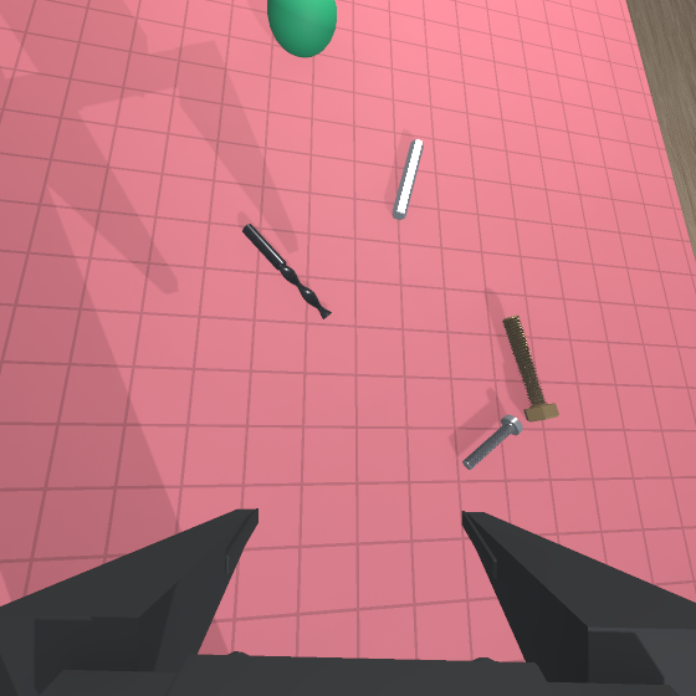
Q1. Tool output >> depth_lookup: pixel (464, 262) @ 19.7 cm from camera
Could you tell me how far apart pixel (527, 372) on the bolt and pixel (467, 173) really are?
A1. 11.5 cm

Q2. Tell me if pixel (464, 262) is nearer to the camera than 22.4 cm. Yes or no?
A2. yes

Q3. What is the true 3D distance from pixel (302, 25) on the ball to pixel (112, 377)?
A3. 18.5 cm

